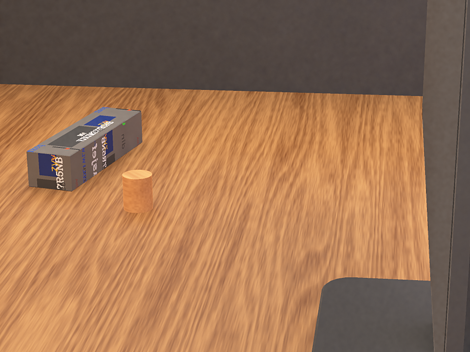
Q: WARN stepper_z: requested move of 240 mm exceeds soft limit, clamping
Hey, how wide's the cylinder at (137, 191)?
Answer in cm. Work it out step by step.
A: Distance from the camera ≈ 116.8 cm
Edges: (123, 191), (152, 190)
Apparent span = √((152 − 123)² + (191 − 190)²) = 29 px
Focal length ≈ 1190 px
True span = distance from the camera × apparent span / focal length = 116.8 × 29 / 1190 = 2.8 cm
